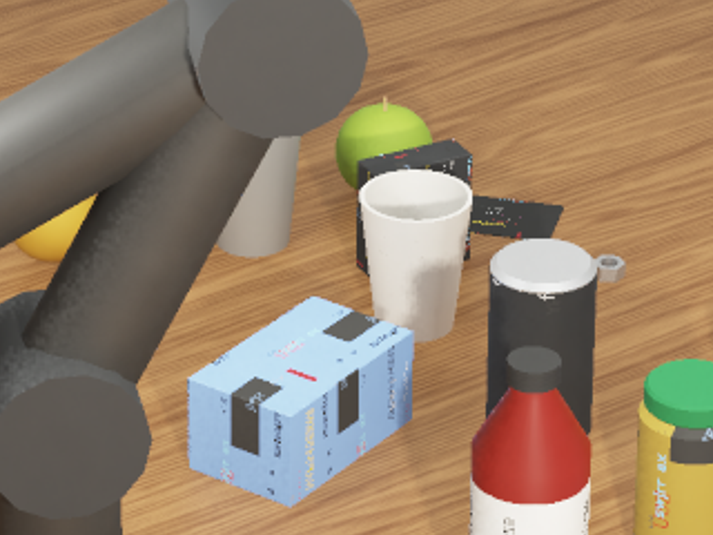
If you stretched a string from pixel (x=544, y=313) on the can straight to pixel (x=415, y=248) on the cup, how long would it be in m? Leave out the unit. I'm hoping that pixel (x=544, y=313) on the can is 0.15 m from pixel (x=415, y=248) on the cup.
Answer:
0.16
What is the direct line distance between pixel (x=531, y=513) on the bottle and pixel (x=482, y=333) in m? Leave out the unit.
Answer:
0.4
